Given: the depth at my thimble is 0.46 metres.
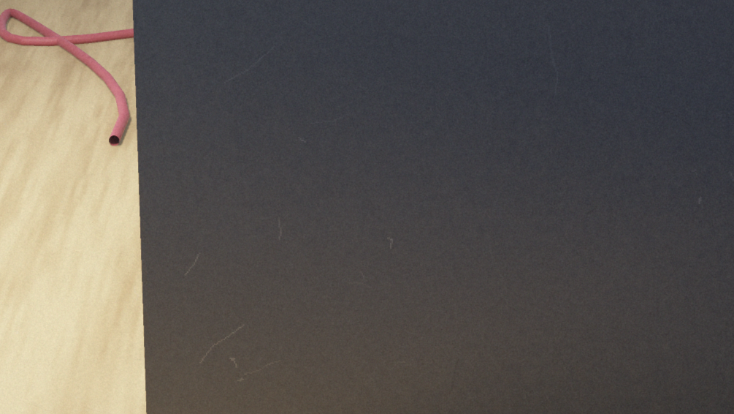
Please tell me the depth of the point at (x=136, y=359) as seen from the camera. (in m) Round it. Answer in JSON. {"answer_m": 0.74}
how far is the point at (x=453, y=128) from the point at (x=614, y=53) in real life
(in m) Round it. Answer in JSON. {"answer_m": 0.04}
